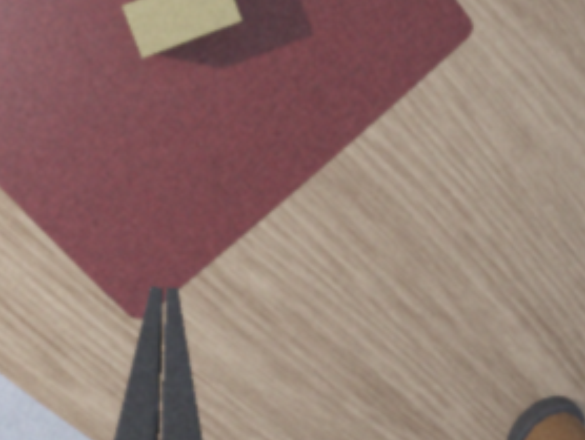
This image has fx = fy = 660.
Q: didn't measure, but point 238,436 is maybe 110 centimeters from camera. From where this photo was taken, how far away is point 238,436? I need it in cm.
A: 59.3 centimeters
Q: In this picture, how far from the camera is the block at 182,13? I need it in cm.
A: 41.8 centimeters
